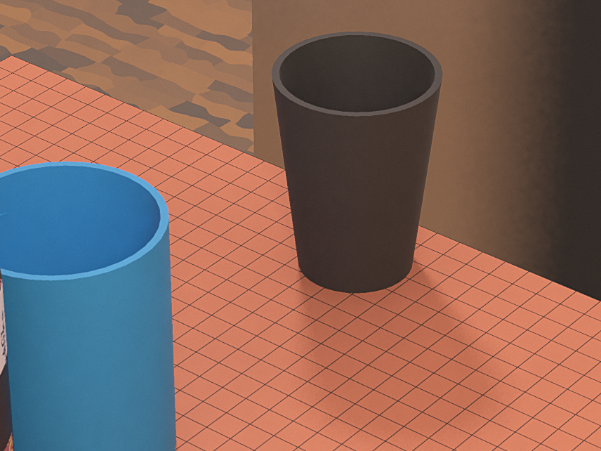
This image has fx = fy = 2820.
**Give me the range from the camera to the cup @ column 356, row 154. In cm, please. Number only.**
111

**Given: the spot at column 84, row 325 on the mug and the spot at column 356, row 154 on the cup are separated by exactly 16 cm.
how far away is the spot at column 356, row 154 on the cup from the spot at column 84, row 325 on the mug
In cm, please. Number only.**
16

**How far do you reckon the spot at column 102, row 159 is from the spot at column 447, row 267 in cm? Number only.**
17

